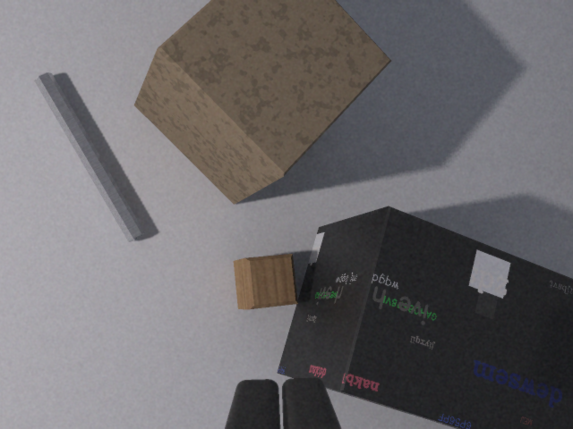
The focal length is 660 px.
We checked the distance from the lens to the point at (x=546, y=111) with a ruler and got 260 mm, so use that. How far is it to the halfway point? 130 mm
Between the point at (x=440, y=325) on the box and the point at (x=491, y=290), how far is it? 19 mm
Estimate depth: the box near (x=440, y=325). 175 mm
